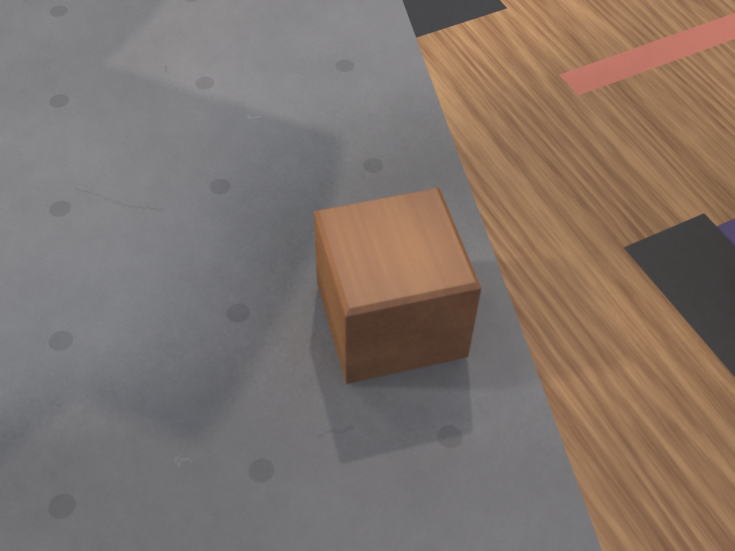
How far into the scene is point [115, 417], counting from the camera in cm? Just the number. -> 24.5
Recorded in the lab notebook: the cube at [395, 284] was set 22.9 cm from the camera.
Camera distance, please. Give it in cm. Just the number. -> 22.9
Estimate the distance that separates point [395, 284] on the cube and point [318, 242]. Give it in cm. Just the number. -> 3
